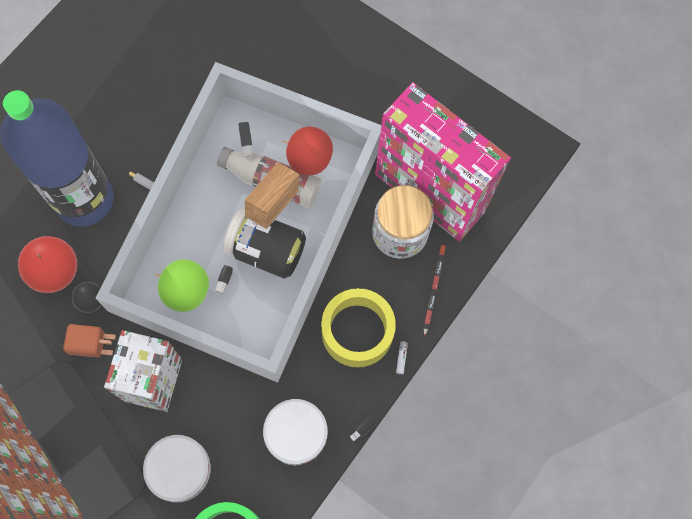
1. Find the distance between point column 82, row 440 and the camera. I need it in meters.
1.254 m
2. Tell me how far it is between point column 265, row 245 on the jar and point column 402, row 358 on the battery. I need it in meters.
0.244 m
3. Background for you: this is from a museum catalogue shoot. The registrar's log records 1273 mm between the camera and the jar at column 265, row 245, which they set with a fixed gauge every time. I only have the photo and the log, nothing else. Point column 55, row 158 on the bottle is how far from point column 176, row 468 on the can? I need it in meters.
0.424 m
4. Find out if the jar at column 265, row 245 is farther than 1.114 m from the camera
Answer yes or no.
yes
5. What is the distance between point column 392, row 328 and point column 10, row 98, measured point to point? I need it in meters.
0.561 m
